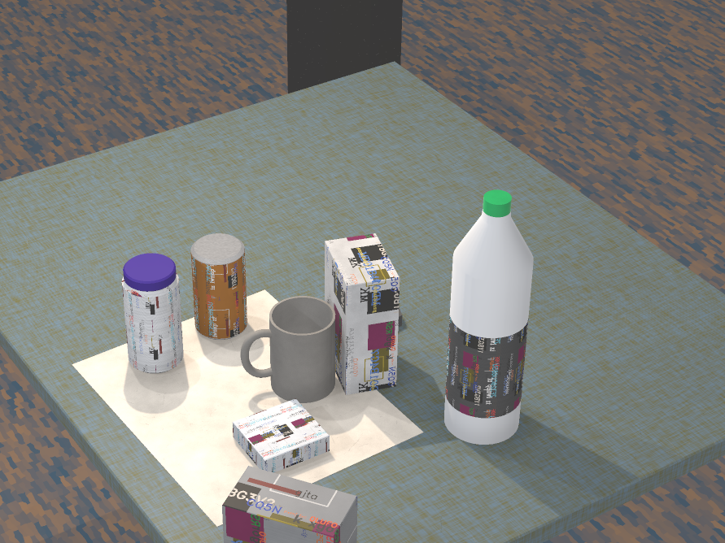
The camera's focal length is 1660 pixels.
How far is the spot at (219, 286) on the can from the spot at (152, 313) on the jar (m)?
I get 0.1 meters.

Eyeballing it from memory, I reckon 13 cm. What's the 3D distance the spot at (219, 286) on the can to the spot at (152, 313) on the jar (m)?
Just about 0.1 meters.

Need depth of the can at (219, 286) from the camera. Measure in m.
2.02 meters from the camera.

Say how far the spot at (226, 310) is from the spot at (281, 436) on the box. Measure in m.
Just about 0.22 meters.

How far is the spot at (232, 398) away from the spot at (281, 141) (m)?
Somewhere around 0.61 meters.

